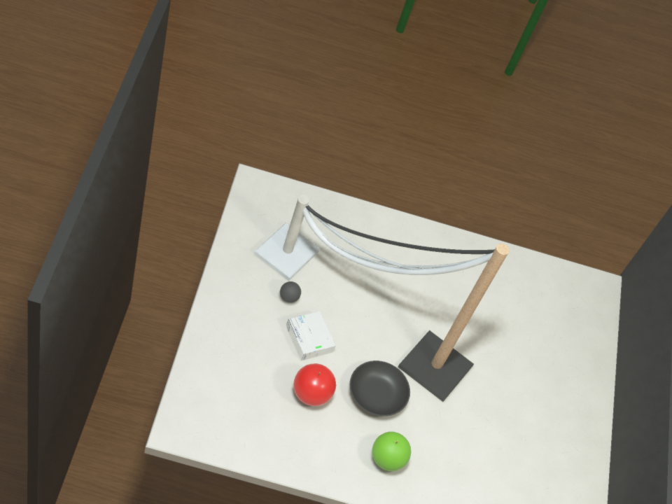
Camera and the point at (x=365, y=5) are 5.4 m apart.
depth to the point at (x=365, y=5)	5.4 m
